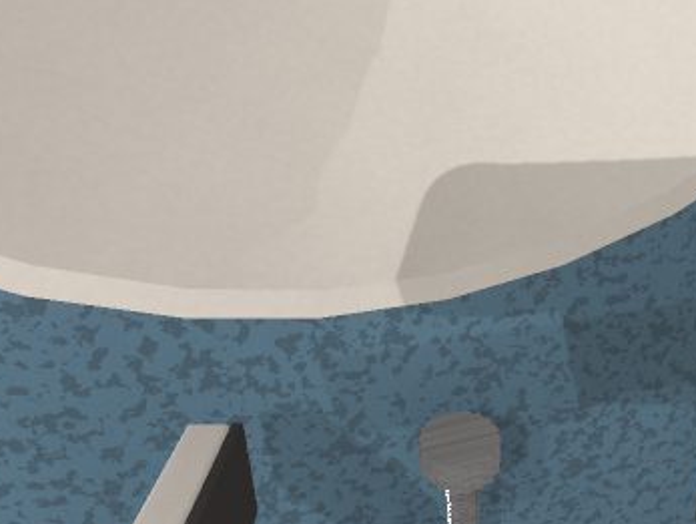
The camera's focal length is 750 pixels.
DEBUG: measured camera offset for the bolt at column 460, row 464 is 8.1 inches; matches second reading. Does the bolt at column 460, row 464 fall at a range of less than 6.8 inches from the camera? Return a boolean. false
